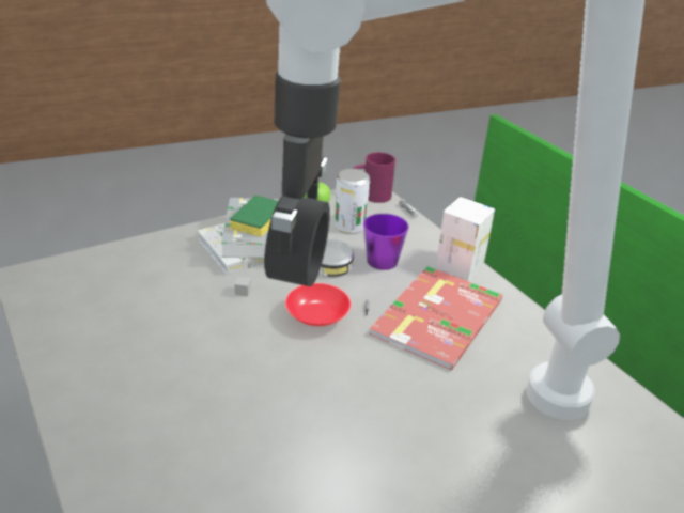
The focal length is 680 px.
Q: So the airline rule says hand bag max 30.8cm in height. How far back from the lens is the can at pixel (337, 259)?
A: 127.8cm
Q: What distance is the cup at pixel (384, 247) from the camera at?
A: 127.5cm
